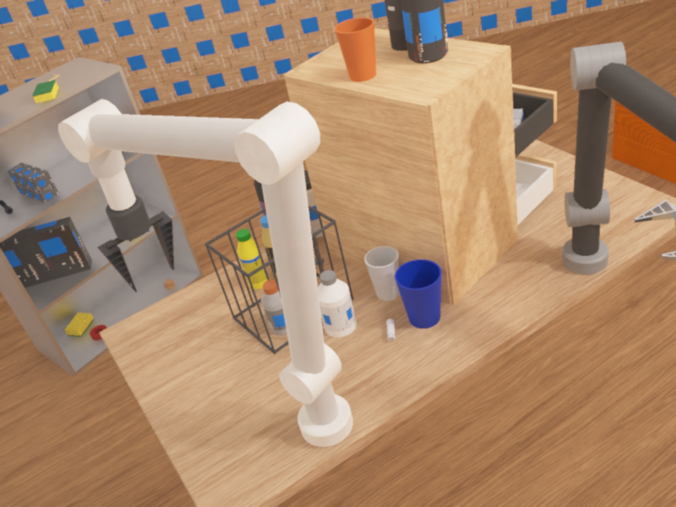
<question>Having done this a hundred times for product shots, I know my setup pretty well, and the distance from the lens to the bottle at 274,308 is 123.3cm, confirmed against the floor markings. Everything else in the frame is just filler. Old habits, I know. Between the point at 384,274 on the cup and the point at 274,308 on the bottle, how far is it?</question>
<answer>Straight line: 20.4cm.</answer>
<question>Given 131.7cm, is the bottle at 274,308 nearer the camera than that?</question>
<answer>Yes.</answer>
